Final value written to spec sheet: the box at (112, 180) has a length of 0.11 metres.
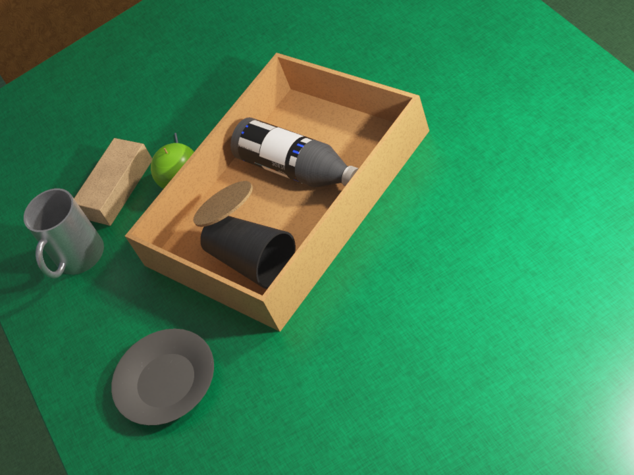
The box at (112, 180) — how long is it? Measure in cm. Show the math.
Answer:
Physical size = 11.0 cm (your figure)
No estimate is needed, so the answer is 11.0 cm.
